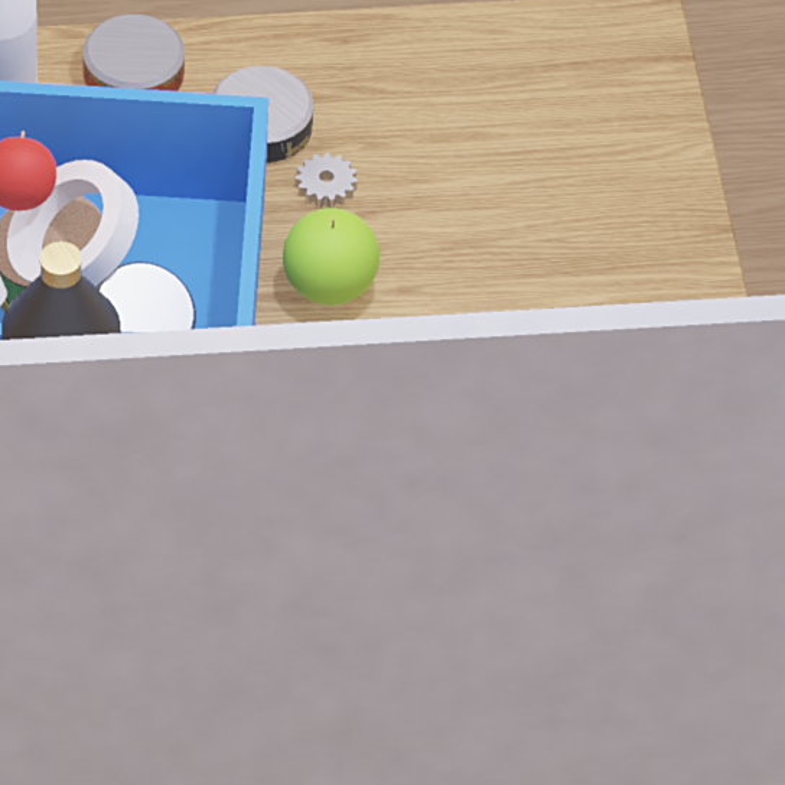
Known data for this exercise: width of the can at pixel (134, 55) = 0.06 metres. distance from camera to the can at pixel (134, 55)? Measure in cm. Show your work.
Physical size = 6.0 cm (given)
Endpoints: (84, 48), (183, 54)
Apparent size = sqrt((183 - 84)**2 + (54 - 48)**2) = 99 px
Focal length ~ 4450 px
Depth = focal length * physical size / apparent size = 4450 * 6.0 / 99 = 269.7 cm
